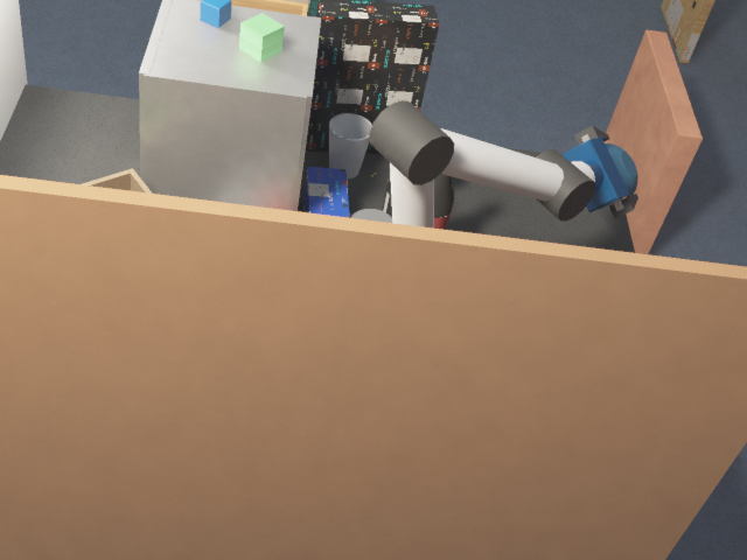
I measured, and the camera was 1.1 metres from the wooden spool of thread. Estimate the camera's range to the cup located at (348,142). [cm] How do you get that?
True size ≈ 9.8 cm
Edges: (343, 168), (352, 114)
Size in the image = √((352 - 343)² + (168 - 114)²) = 55 px
Focal length ≈ 1030 px
Depth = focal length · true size / size in the image = 1030 · 9.8 / 55 = 183.5 cm
